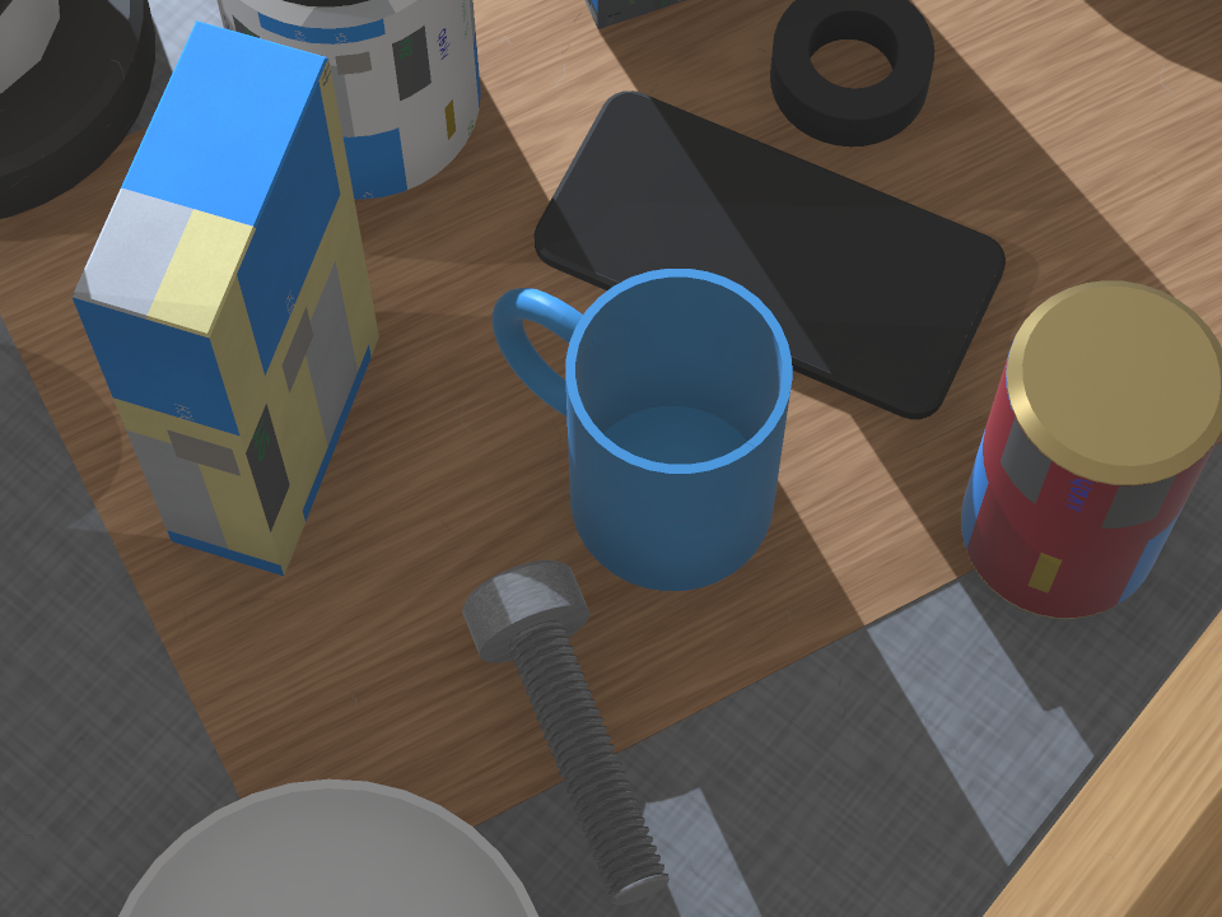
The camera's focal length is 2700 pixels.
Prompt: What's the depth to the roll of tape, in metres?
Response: 0.95 meters

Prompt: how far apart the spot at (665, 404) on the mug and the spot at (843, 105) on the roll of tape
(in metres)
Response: 0.13 meters

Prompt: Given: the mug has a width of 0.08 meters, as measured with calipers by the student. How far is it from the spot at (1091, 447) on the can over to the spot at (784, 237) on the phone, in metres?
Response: 0.2 meters

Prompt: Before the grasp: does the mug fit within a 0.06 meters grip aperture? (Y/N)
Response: N

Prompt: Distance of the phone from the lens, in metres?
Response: 0.99 meters

